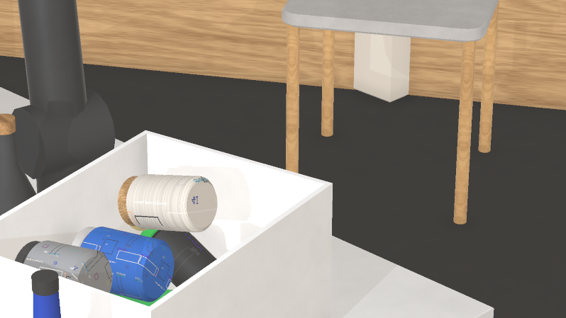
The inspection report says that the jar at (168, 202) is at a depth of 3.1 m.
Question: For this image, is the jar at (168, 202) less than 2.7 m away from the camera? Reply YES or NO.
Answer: NO

